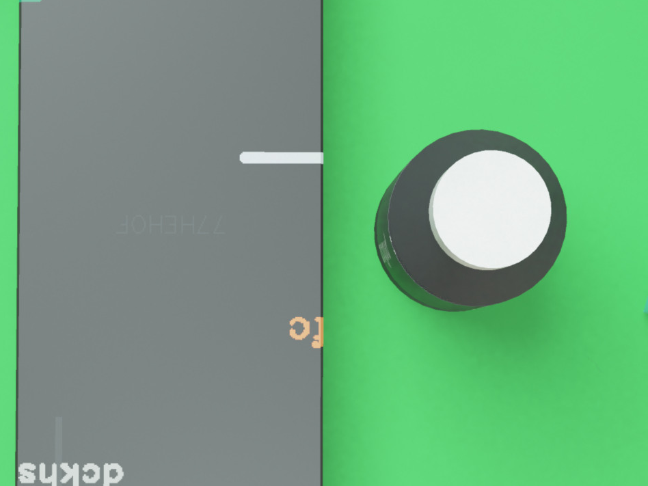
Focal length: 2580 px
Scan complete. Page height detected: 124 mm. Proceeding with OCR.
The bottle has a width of 47 mm.
